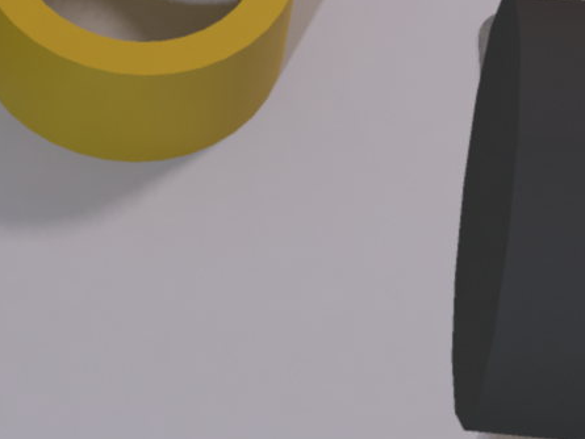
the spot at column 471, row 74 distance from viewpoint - 104 centimetres
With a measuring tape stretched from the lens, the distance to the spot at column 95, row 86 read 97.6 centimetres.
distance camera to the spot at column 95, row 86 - 97.6 centimetres
